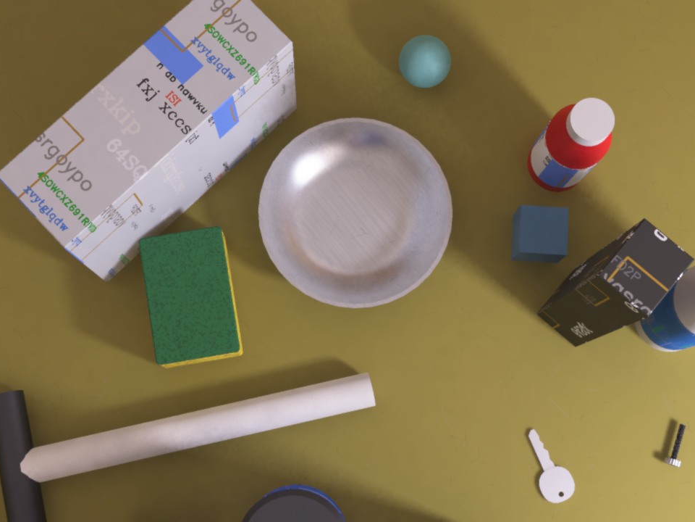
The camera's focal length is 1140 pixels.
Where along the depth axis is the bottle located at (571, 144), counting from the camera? about 782 millimeters
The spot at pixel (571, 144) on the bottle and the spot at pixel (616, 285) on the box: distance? about 146 millimeters
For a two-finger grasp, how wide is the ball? about 39 millimeters
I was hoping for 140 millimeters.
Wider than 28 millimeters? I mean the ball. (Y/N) Y
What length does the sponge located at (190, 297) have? about 95 millimeters
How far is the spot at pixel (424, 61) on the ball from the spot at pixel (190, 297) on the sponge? about 247 millimeters
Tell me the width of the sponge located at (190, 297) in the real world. about 62 millimeters
